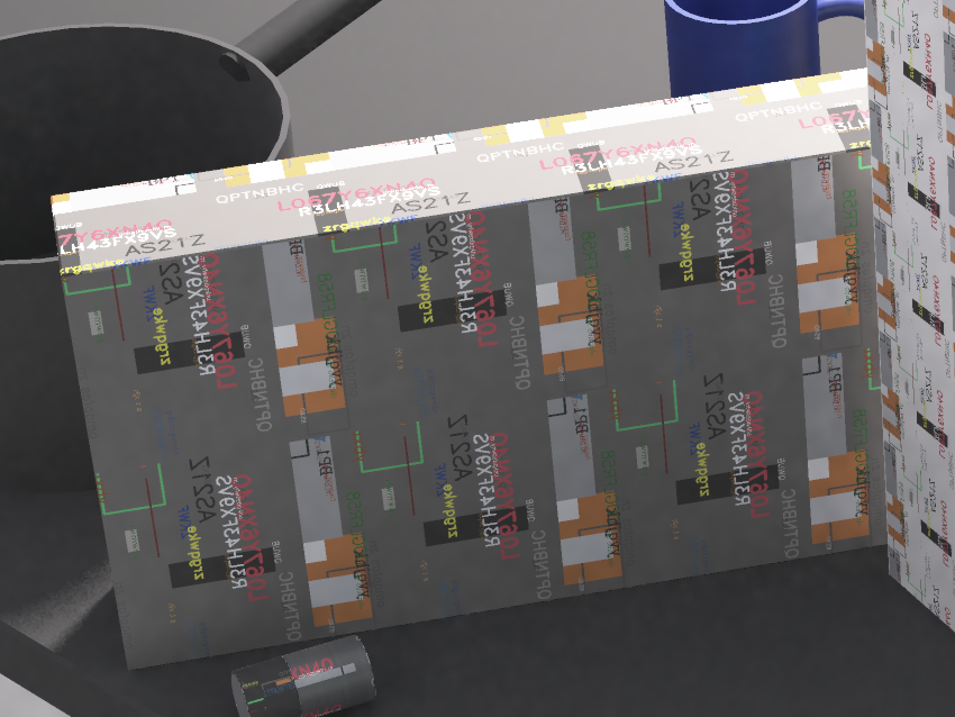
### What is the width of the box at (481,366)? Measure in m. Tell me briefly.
0.19 meters or so.

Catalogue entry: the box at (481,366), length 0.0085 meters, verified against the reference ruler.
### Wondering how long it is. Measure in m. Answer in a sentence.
0.0085 meters can't be right. It looks like about 0.3 meters.

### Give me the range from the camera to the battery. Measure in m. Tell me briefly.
1.53 meters, roughly.

